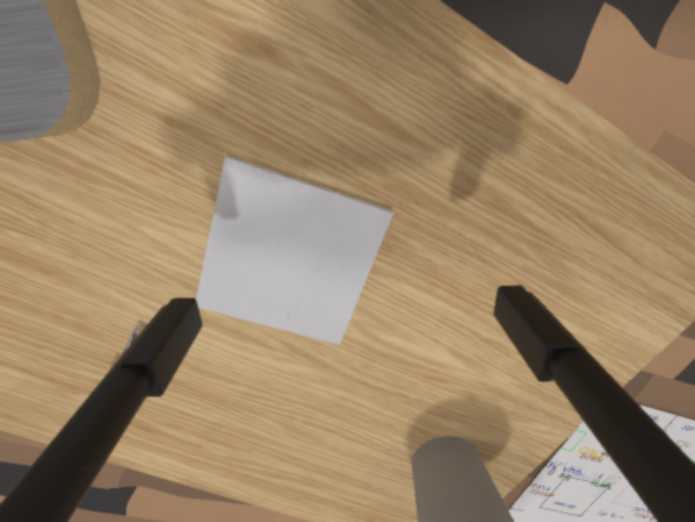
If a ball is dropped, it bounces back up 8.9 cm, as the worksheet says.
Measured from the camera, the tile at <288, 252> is 18.7 cm away.
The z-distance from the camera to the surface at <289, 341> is 21.7 cm.
